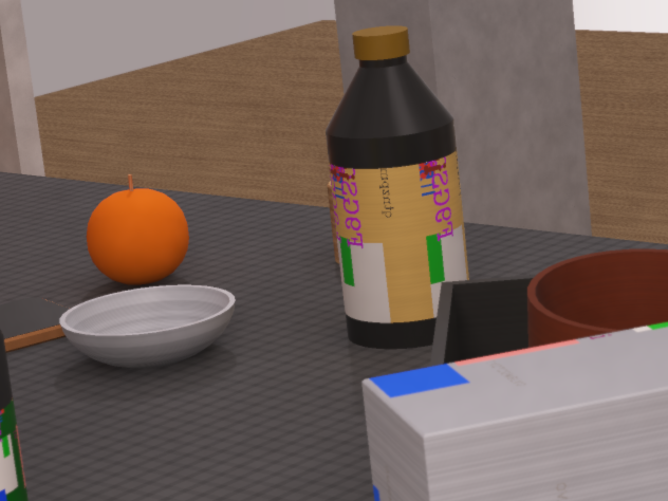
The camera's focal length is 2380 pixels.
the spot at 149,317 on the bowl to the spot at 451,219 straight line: 0.6 feet.
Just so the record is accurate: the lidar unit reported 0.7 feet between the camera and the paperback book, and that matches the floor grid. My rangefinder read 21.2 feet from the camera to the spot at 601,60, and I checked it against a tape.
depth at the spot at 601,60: 21.2 feet.
